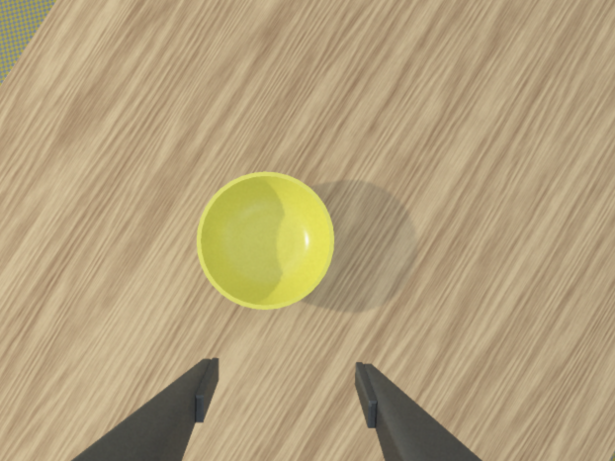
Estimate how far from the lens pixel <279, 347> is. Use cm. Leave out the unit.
38

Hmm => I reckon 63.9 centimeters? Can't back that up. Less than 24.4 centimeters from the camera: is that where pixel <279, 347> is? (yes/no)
No.

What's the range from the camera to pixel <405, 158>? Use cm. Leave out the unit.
39.2

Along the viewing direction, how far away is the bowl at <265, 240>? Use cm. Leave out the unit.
38.4

